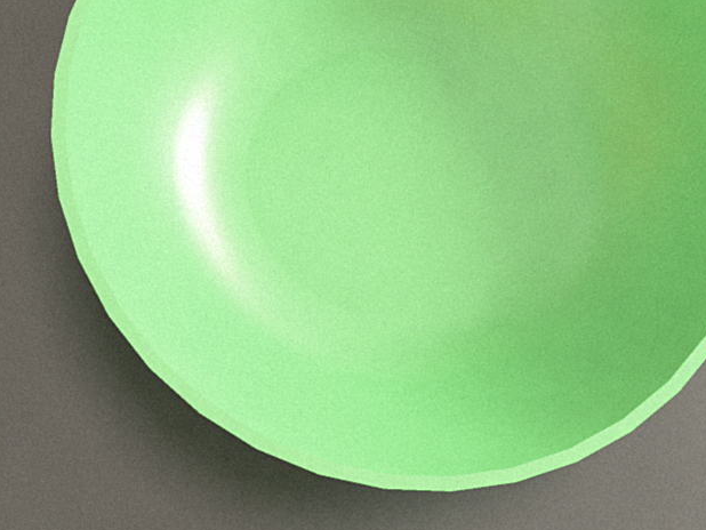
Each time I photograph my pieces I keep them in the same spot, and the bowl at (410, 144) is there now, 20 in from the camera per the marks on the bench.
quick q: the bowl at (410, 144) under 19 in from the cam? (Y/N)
N
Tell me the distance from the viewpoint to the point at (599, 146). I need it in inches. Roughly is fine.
~20 in
